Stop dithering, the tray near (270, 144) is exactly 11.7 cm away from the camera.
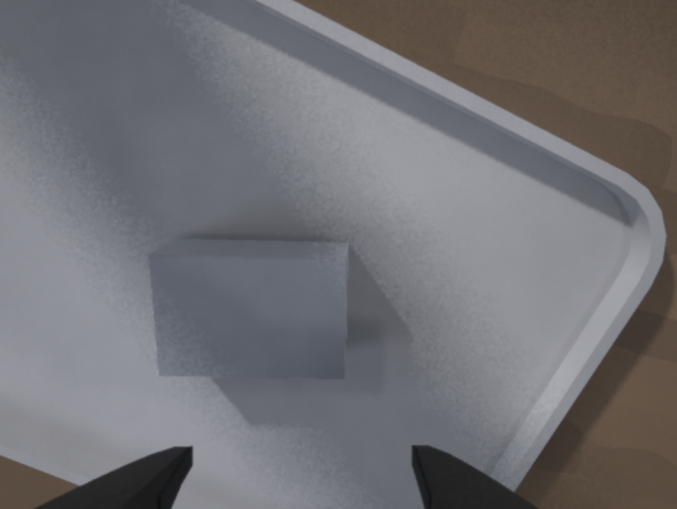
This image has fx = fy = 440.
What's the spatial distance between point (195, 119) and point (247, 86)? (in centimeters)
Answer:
1.6 cm
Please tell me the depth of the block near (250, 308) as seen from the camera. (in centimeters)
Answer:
11 cm
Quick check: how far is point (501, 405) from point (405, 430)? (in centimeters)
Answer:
3 cm
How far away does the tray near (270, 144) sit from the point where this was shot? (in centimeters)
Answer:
11.7 cm
